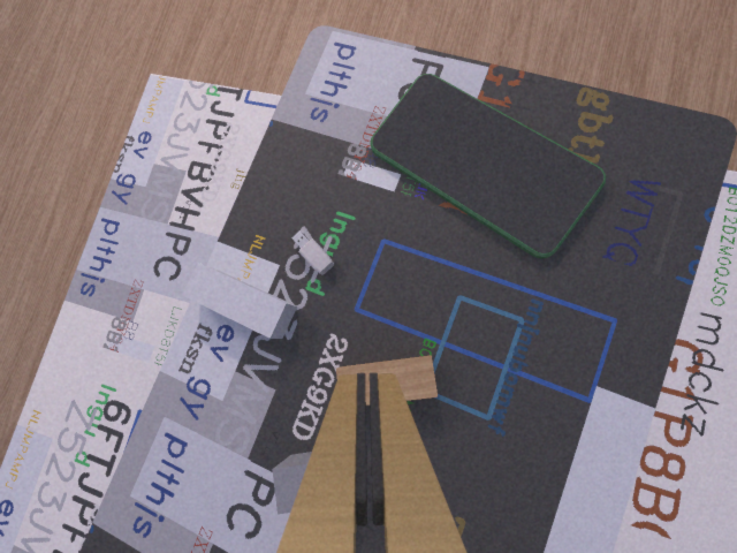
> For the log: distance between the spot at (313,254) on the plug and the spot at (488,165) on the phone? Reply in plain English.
13.9 cm
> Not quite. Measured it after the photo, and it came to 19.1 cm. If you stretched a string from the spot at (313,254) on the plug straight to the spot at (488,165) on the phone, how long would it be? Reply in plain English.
Straight line: 19.1 cm.
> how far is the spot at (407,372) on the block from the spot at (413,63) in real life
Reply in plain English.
I get 32.5 cm.
